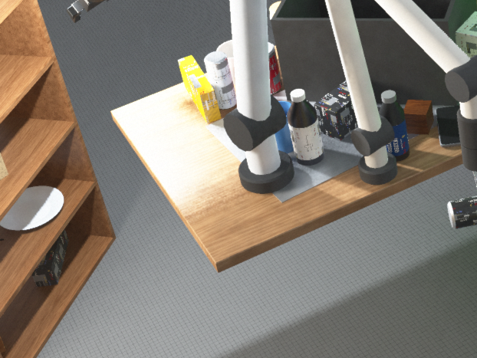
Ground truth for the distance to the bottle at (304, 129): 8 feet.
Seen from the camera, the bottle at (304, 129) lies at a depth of 8 feet.
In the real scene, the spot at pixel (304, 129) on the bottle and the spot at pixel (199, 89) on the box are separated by 1 foot, point to point.
